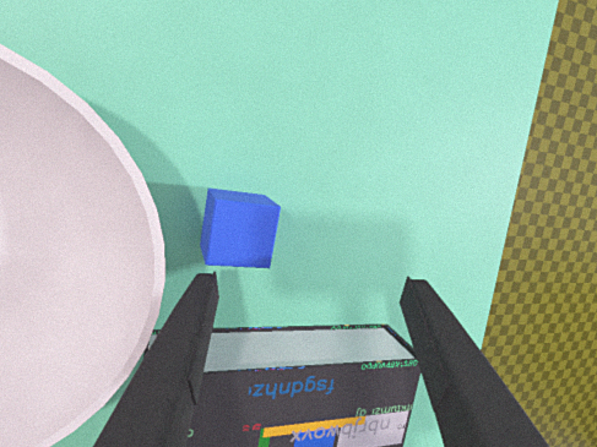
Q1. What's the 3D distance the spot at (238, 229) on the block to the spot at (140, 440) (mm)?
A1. around 66mm

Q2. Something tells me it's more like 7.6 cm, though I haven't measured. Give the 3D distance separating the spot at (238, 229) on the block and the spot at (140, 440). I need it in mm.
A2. around 66mm

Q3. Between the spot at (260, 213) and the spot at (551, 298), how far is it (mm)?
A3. around 1674mm

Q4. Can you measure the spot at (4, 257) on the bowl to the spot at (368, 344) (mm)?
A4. around 151mm

